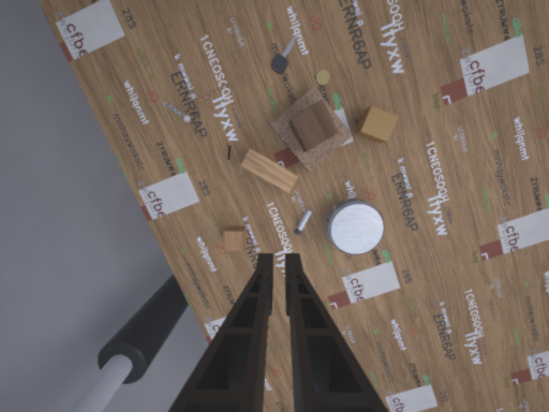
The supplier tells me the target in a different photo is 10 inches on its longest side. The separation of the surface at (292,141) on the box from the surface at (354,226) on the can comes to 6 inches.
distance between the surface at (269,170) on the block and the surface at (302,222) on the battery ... 3.9 inches
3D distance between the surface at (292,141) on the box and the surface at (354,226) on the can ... 6 inches
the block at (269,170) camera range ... 12.8 inches
